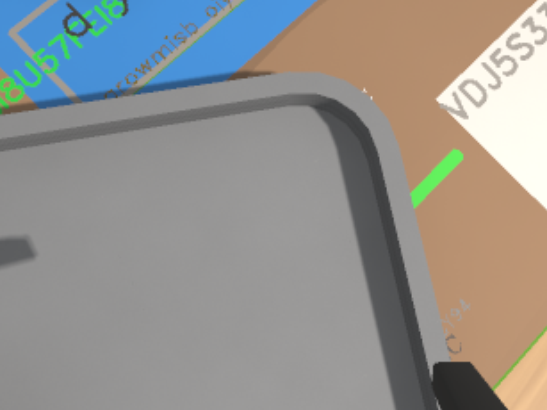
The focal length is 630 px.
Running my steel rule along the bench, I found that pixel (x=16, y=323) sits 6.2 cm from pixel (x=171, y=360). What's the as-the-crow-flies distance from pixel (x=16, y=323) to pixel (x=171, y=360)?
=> 6.2 cm
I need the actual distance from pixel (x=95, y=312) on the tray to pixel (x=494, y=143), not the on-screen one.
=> 18.9 cm
